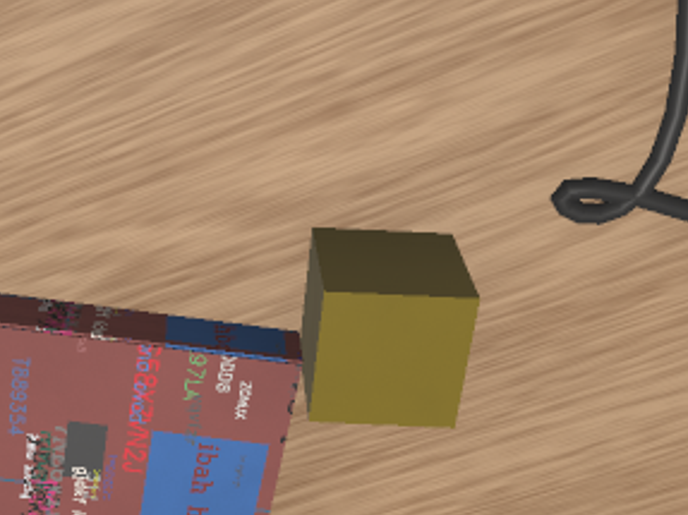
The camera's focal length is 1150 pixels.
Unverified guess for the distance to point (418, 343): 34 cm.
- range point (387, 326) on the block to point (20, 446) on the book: 13.1 cm
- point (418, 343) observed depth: 33.9 cm
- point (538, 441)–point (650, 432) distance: 3.9 cm
